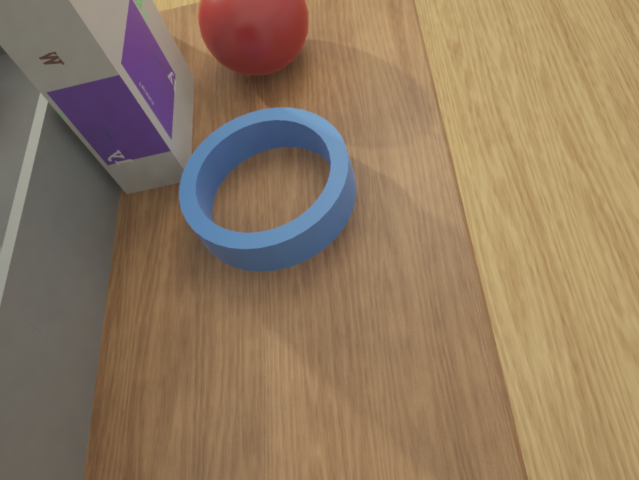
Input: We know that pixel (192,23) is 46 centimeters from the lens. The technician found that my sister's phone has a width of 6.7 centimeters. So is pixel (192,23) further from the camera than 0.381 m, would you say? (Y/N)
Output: Y
